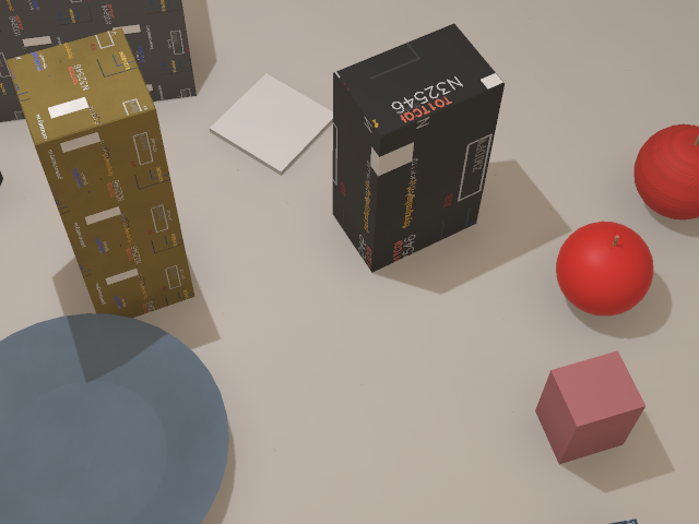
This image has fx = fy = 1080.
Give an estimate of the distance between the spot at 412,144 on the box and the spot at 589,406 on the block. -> 20.4 cm
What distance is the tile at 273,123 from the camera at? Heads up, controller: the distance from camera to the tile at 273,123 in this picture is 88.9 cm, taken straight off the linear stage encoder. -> 88.9 cm
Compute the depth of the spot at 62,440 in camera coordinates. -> 73.9 cm
